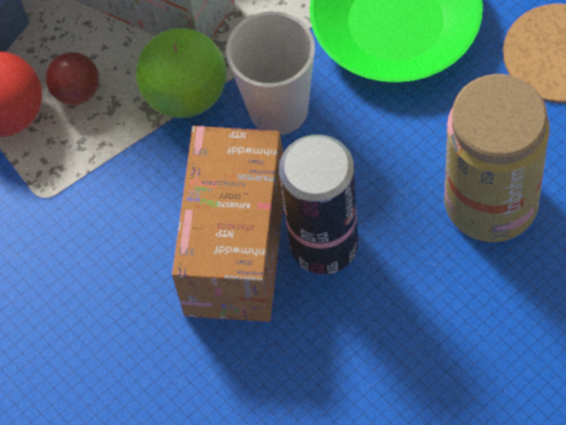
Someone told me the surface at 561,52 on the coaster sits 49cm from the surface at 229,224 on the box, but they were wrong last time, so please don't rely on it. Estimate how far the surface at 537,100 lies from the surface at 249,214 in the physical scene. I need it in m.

0.23 meters

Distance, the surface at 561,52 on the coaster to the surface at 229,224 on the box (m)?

0.33 meters

